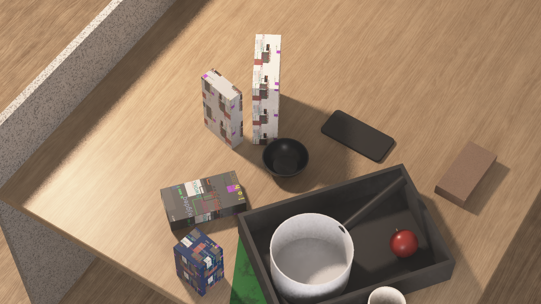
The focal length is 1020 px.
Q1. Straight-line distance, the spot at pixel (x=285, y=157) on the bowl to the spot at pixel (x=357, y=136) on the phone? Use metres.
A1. 0.18 metres.

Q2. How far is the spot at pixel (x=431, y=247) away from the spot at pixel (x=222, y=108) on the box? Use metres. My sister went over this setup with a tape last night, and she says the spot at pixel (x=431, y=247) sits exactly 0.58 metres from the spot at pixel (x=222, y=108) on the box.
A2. 0.58 metres.

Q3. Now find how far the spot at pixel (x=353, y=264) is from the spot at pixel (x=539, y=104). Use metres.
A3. 0.68 metres.

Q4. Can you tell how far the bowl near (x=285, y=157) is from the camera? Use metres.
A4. 2.49 metres.

